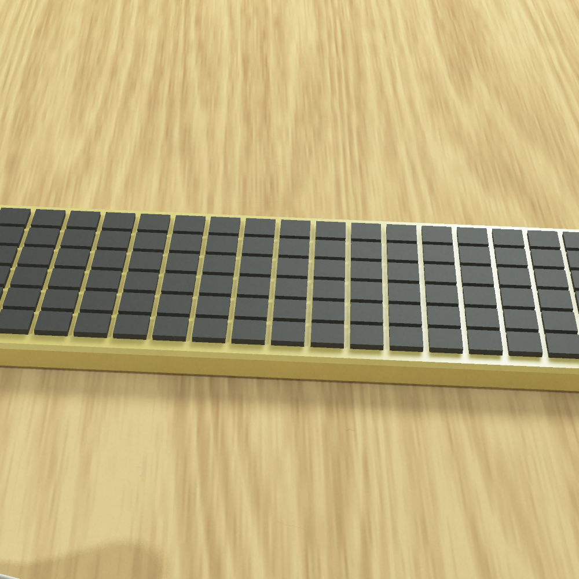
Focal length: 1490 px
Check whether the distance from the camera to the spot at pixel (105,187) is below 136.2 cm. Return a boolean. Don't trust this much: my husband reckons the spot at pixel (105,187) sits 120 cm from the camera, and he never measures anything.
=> True.
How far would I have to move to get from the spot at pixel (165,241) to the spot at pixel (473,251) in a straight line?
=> About 16.3 cm.
